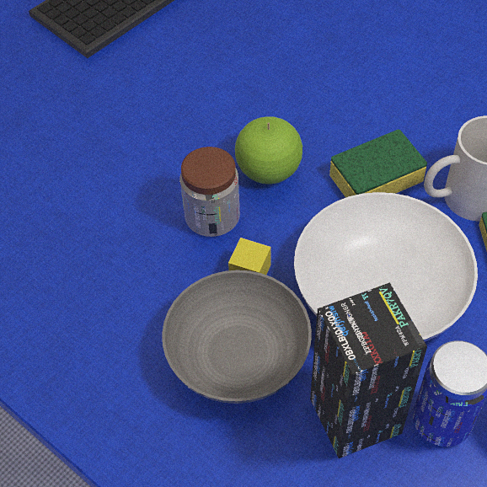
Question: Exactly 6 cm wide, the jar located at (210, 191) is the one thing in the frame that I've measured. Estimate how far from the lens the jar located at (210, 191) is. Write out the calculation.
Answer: Actual size ≈ 6.0 cm, as given
Opposite edges: (182, 193), (239, 190)
Apparent size = √((239 - 182)² + (193 - 190)²) = 57 px
Focal length ≈ 900 px
Depth = focal length × actual size / apparent size = 900 × 6.0 / 57 = 94.7 cm
